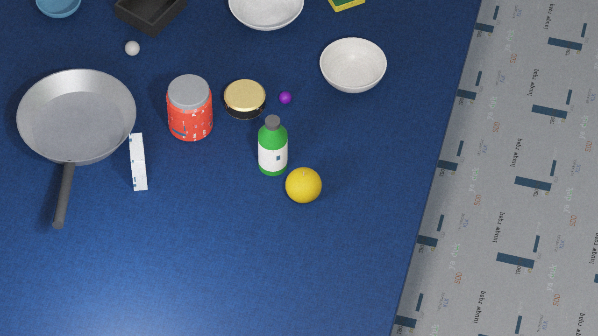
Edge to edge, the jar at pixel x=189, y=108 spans 0.09 m.
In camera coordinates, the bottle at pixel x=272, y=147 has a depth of 3.38 m.
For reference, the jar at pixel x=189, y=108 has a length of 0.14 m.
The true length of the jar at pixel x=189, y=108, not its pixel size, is 0.14 m.
